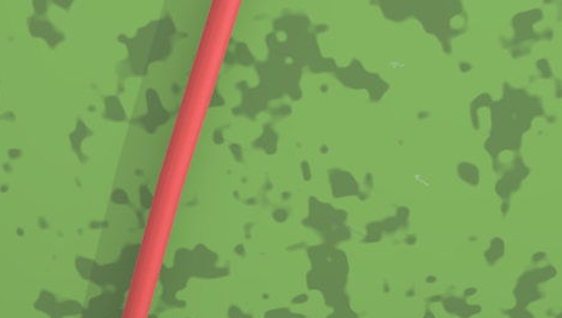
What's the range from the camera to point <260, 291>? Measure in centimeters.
15.8 centimetres
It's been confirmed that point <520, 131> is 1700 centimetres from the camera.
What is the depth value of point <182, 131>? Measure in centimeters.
14.3 centimetres
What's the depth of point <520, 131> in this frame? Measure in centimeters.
It looks closer to 14.5 centimetres, so I'd double-check that 1700 centimetres.
